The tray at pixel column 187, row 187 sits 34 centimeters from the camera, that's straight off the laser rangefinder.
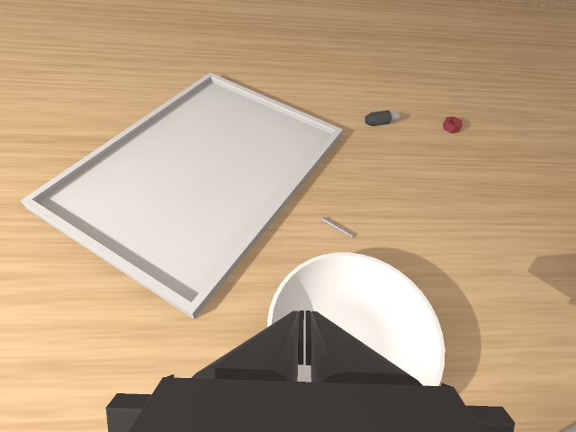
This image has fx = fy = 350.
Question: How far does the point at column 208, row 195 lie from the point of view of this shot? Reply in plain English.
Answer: It's 33.6 centimeters away.

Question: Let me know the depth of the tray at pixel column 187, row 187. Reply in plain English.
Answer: 34 centimeters, going by the figure you gave.

